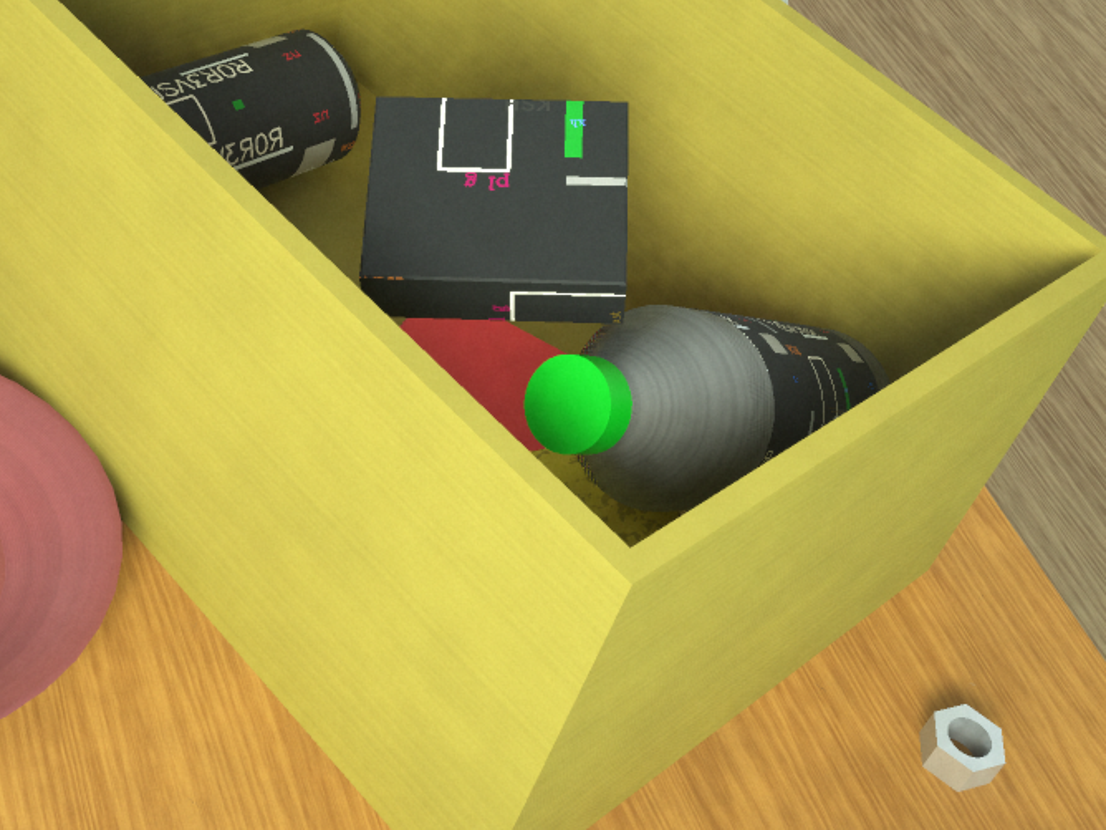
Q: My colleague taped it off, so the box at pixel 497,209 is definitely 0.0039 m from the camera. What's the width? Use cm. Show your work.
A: 0.0039 m can't be right, so I'll go by the picture.
Depth: about 56.6 cm
Endpoints: (366, 207), (626, 212)
Apparent size = sqrt((626 - 366)^2 + (212 - 207)^2) = 260 px
Focal length: about 1780 px
Real size = depth * apparent size / focal length = 56.6 * 260 / 1780 = 8.3 cm
